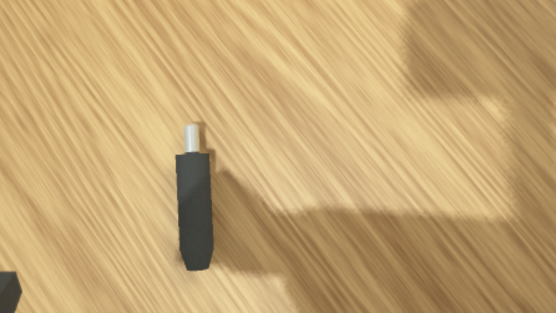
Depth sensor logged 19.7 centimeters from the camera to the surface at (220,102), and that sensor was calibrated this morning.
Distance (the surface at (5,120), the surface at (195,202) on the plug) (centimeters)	9.3
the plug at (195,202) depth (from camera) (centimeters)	18.6
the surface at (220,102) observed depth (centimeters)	19.7
